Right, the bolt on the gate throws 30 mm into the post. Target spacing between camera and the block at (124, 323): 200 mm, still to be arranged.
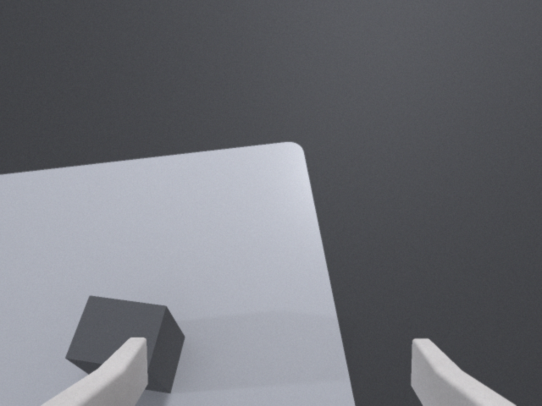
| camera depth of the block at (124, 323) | 271 mm |
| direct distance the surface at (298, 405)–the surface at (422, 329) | 99 mm |
